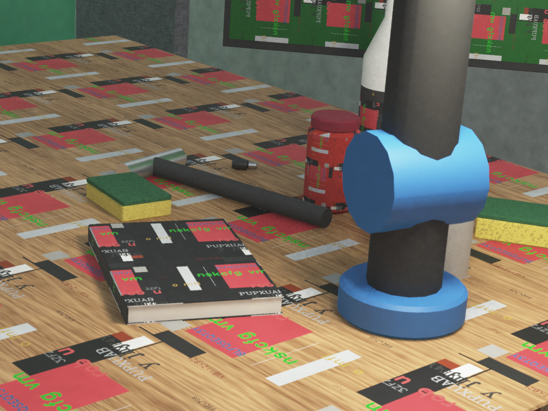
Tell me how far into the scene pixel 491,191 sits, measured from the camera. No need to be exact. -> 166 centimetres
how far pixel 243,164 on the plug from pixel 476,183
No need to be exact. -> 55 centimetres
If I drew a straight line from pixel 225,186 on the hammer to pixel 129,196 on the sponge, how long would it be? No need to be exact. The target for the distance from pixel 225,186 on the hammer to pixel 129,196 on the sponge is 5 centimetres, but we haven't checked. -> 14 centimetres
